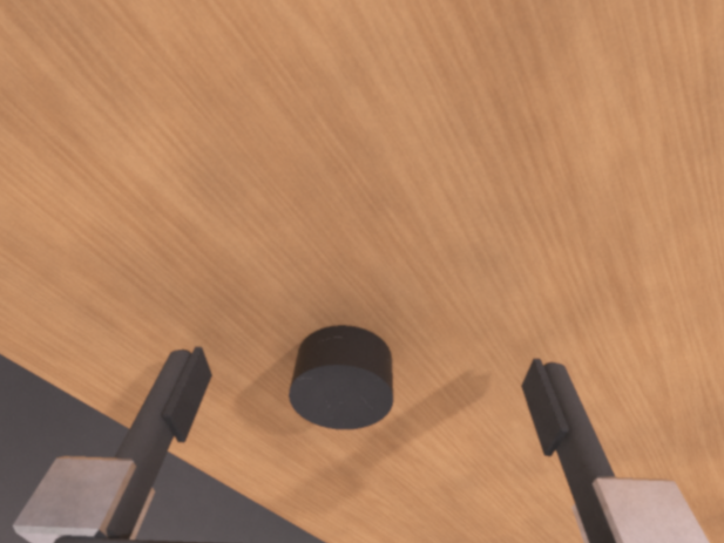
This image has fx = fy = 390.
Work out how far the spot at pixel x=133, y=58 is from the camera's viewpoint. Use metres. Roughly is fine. about 0.09 m
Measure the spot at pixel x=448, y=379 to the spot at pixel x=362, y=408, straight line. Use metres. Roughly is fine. about 0.04 m
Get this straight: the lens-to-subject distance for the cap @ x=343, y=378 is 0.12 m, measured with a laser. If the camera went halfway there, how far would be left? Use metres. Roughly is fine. 0.06 m
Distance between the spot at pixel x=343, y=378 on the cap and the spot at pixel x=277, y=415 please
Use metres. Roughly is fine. about 0.06 m
